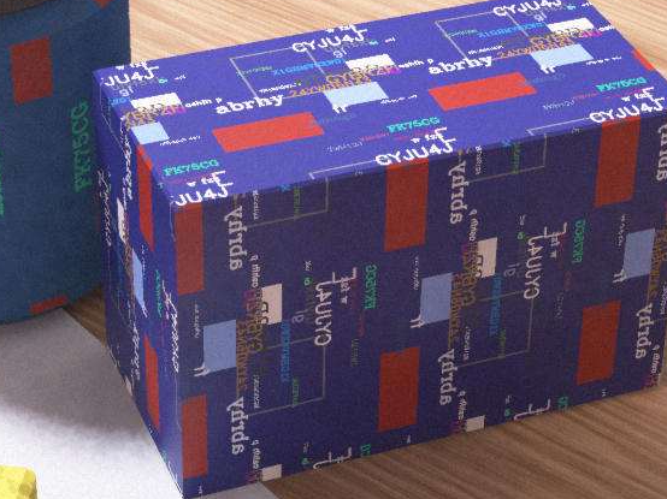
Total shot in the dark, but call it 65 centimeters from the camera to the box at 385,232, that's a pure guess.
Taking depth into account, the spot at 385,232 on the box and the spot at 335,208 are 1.5 centimeters apart.
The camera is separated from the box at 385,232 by 49 centimeters.
